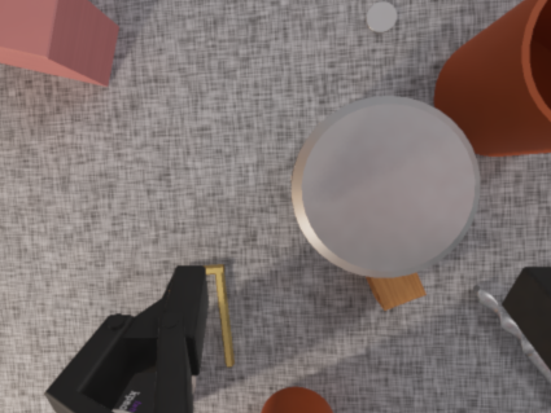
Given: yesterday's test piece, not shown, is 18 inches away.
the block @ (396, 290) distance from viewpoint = 8.9 inches
